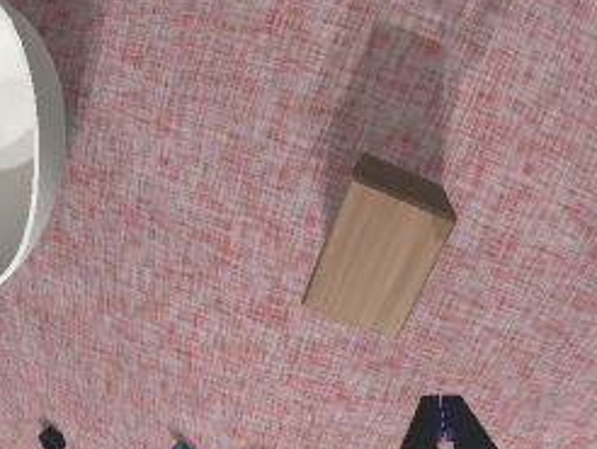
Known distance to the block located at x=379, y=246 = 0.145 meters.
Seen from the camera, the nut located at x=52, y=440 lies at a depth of 0.294 meters.
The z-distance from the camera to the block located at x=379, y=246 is 0.145 meters.
